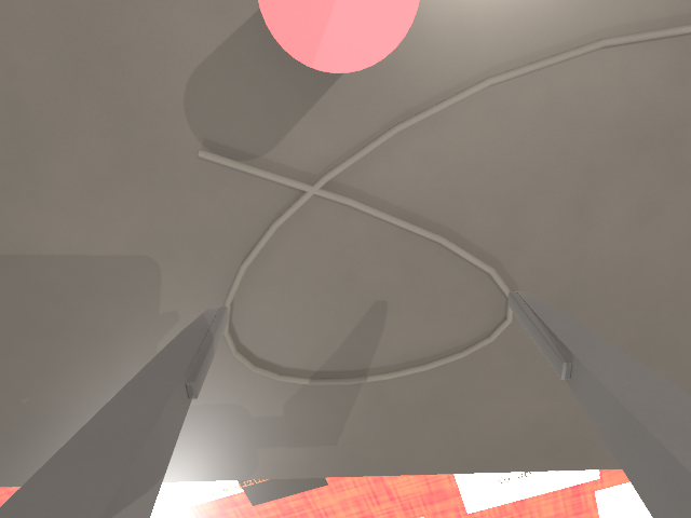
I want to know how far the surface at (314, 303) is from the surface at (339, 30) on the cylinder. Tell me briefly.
My estimate is 14.2 centimeters.
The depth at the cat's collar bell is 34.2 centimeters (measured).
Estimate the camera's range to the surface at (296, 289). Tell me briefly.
I'd estimate 22.6 centimeters.
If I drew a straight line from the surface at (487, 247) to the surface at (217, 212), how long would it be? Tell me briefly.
I get 12.1 centimeters.
